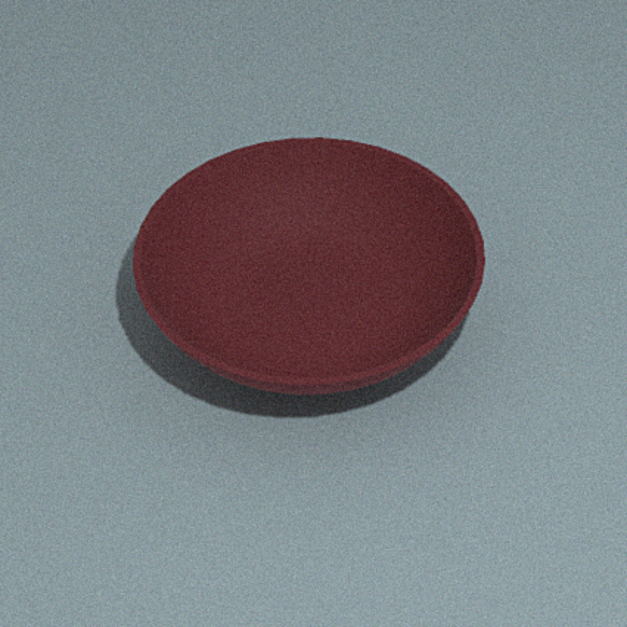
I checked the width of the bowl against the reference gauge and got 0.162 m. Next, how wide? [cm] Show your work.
Physical size ~ 16.2 cm (as stated)
Answer: 16.2 cm
